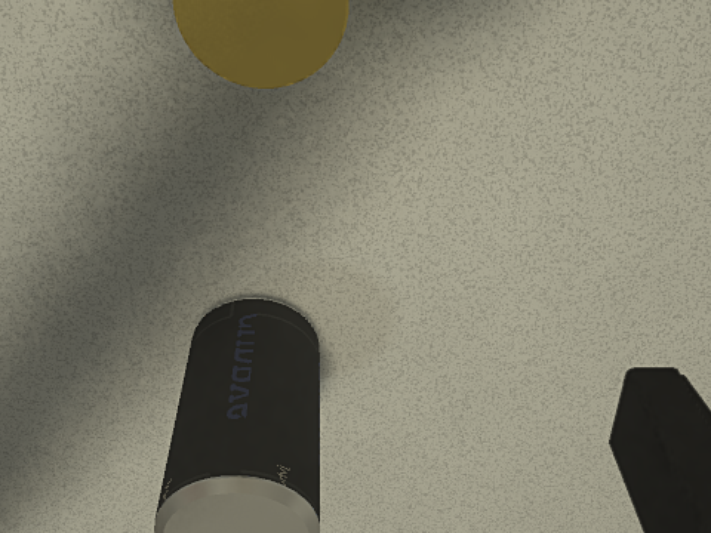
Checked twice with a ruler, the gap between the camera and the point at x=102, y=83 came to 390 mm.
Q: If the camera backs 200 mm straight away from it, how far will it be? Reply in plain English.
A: That would be 590 mm.
